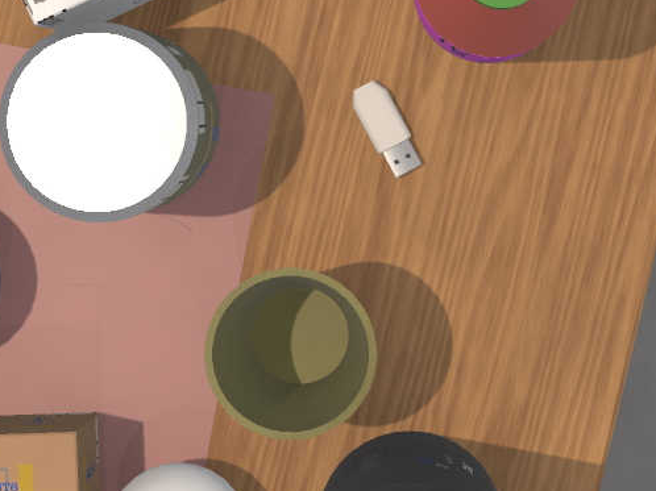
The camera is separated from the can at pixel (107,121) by 37in.
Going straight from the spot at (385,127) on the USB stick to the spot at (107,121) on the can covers 6in.
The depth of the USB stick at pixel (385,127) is 41in.
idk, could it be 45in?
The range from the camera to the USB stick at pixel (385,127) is 41in.
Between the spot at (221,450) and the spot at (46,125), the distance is 7in.
